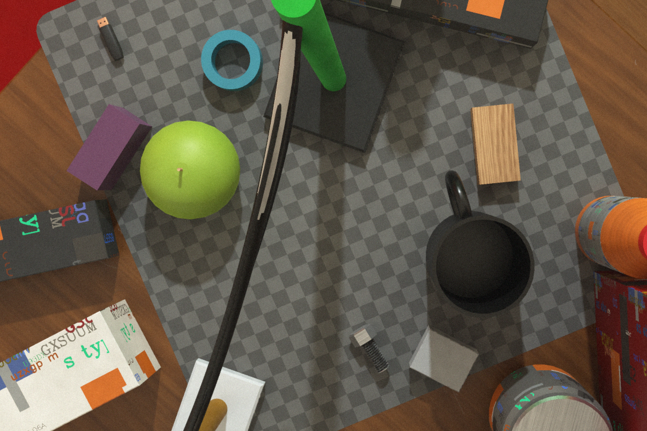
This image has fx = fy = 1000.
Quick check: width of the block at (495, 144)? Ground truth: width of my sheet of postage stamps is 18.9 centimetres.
3.5 centimetres
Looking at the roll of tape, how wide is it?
5.1 centimetres
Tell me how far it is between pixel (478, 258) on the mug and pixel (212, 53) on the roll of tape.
27.8 centimetres
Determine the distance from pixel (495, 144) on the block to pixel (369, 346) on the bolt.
19.8 centimetres
